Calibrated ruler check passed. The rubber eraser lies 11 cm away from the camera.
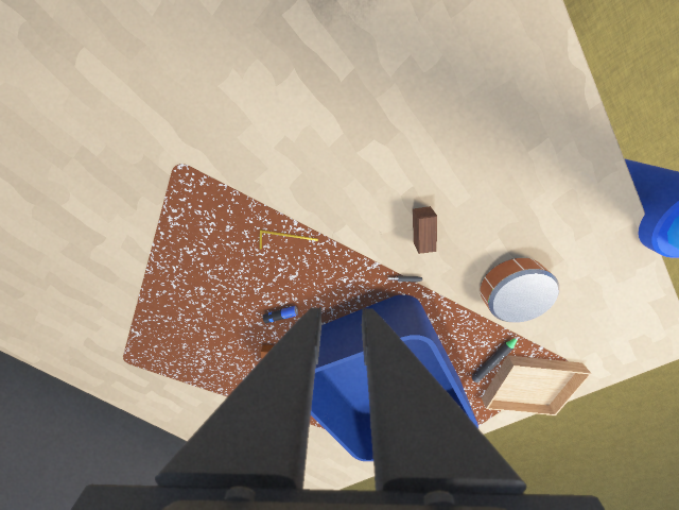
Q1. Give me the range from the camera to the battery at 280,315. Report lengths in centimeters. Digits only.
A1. 40.2

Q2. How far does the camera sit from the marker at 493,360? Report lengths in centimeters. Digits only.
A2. 44.5

